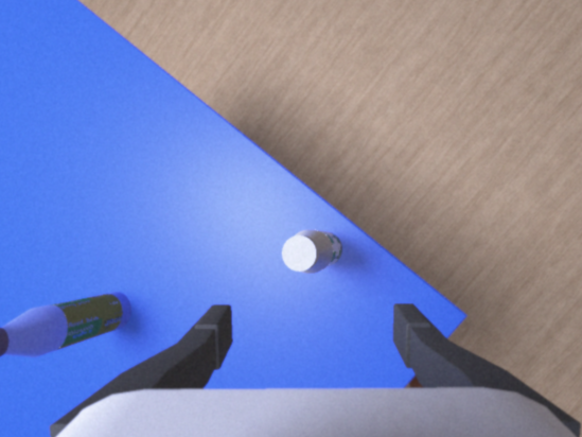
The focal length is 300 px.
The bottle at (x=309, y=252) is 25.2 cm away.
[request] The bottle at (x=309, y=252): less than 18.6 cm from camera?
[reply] no
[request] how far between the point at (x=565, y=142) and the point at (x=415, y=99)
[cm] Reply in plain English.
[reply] Straight line: 56.7 cm.
